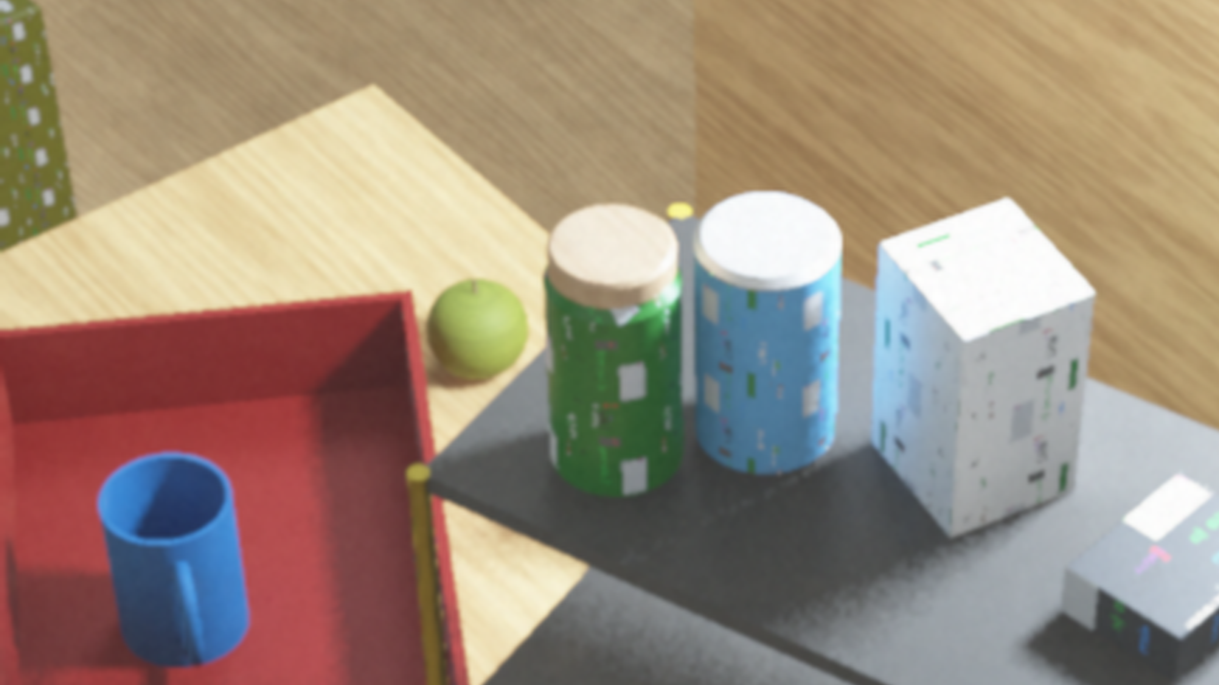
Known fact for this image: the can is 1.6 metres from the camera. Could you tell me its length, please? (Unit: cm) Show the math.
Depth = 160.0 cm (as stated)
Edges: (766, 195), (766, 473)
Size in the image = 473 − 195 = 278 px
Focal length ≈ 3520 px
Actual size = depth × size in the image / focal length = 160.0 × 278 / 3520 = 12.6 cm
